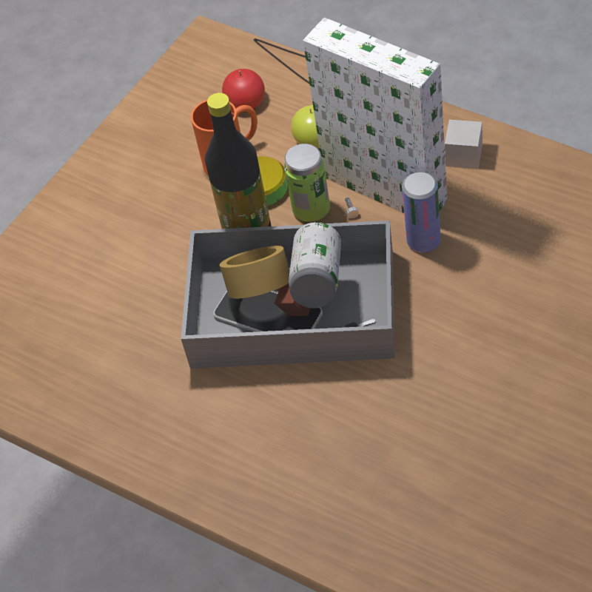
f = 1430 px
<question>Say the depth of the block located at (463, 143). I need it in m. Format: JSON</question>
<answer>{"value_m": 2.27}</answer>
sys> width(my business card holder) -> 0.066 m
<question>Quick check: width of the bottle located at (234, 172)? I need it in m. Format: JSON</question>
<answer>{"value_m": 0.07}</answer>
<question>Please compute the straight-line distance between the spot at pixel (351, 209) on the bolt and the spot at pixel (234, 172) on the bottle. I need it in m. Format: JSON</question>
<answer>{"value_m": 0.24}</answer>
